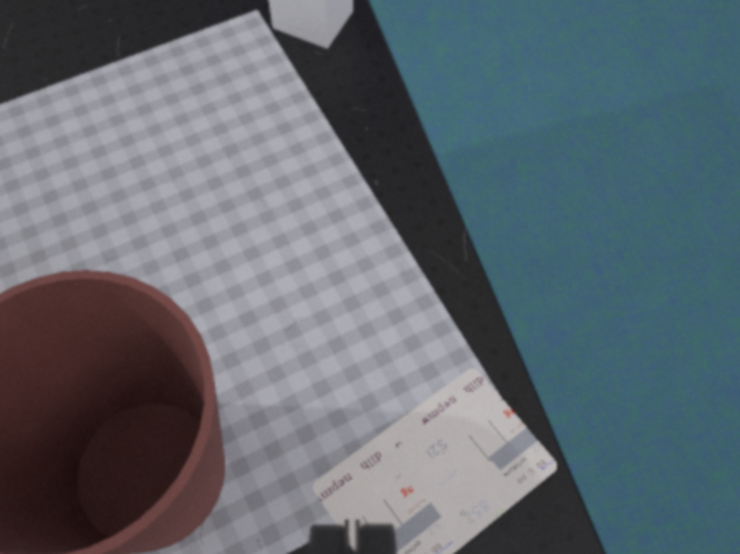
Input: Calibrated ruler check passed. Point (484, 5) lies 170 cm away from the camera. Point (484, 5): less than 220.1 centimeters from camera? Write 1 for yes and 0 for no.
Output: 1
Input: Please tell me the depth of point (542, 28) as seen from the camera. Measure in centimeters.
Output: ~166.9 centimeters
